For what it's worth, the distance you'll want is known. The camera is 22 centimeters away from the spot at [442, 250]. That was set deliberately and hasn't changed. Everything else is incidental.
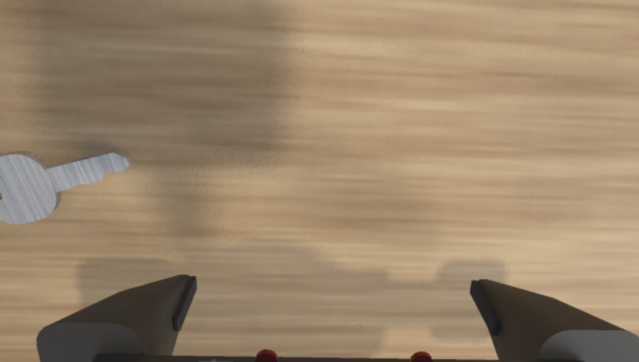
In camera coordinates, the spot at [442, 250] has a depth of 22 centimeters.
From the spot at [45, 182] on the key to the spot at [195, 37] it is 8.4 centimeters.
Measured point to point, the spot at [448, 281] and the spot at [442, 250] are 1.7 centimeters apart.
